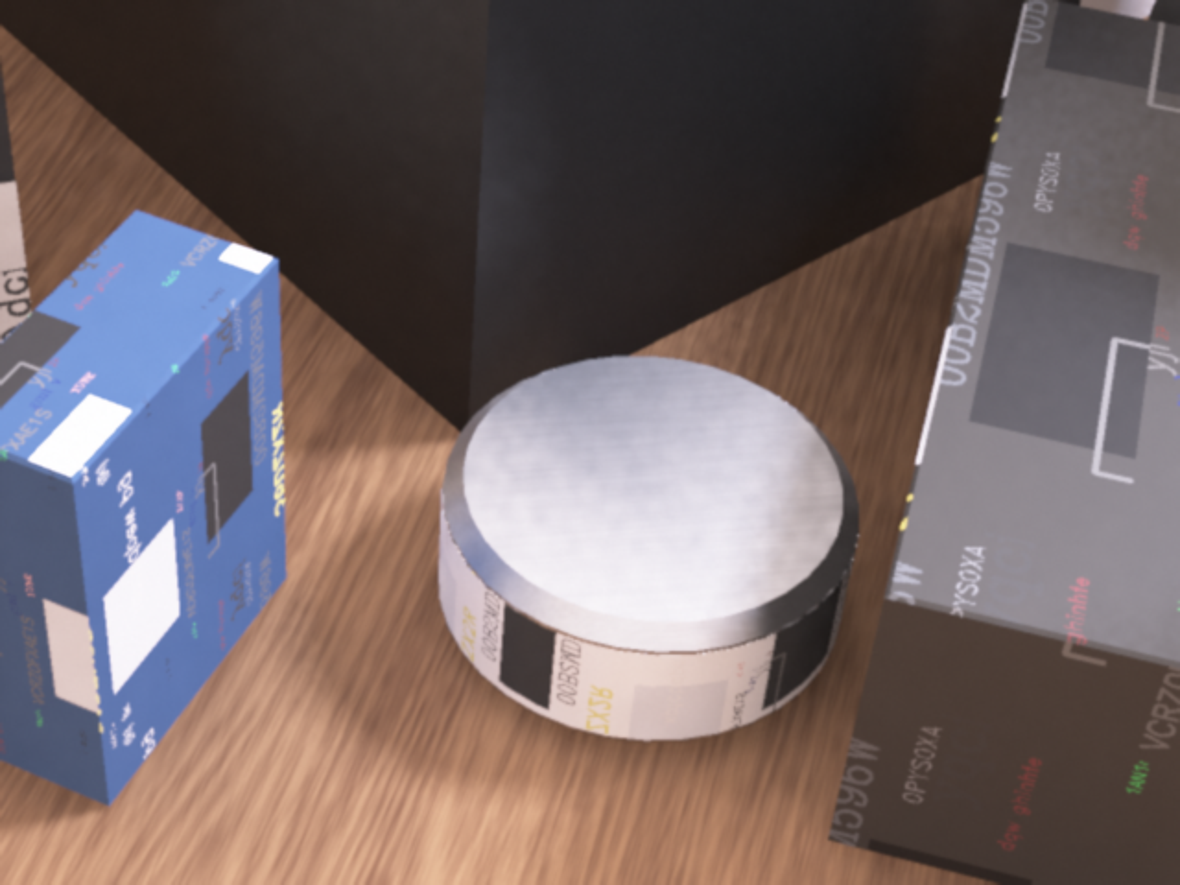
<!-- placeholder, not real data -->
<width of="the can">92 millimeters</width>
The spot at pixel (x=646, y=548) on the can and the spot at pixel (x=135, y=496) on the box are 103 millimeters apart.
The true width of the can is 82 millimeters.
